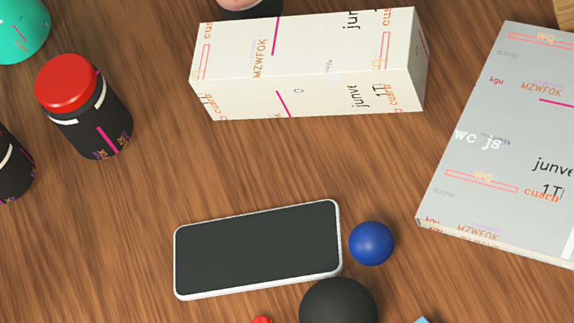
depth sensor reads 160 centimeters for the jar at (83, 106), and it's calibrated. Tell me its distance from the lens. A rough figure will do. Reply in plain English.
You said it's 160 centimeters.

